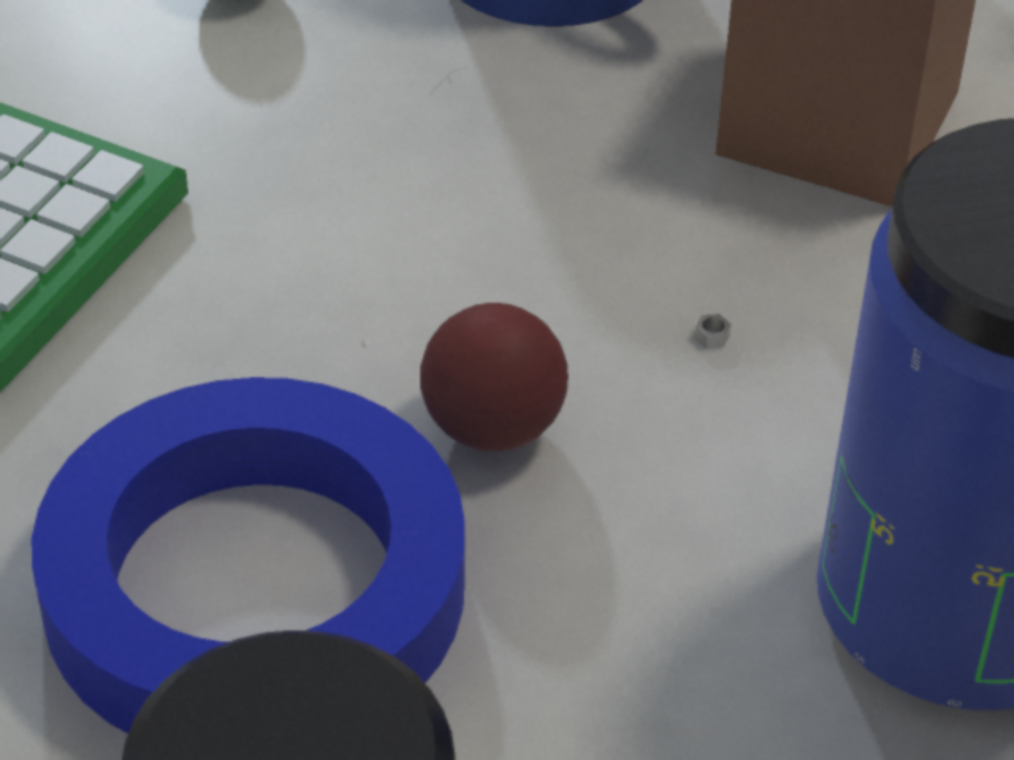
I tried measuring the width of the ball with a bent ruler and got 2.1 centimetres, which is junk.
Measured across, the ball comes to 4.2 centimetres.
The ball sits 65.8 centimetres from the camera.
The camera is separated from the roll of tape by 66.7 centimetres.
